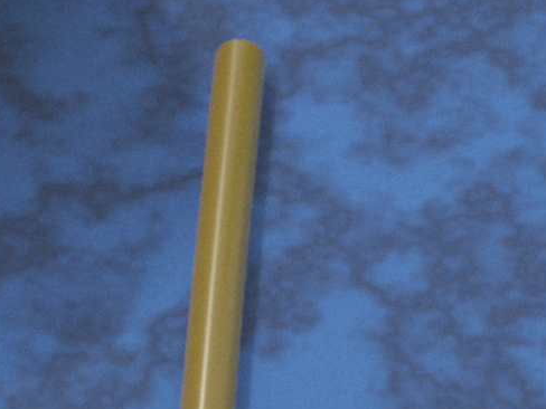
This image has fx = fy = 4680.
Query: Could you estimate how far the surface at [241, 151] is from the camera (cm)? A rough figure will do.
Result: 60 centimetres.
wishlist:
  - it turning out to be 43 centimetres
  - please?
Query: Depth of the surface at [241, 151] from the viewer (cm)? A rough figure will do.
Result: 60 centimetres.
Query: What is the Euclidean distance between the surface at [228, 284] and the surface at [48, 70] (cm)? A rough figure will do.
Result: 5 centimetres.
